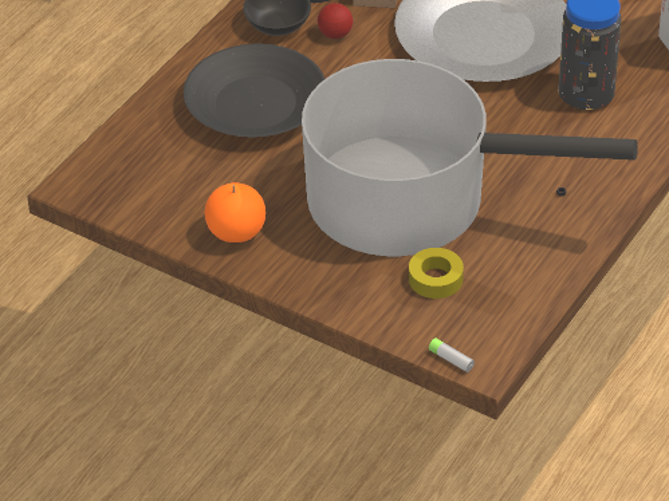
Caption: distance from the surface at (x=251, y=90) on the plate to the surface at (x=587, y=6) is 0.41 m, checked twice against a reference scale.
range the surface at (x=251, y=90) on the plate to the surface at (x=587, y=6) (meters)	0.41
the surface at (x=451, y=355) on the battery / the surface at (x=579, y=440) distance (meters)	1.01
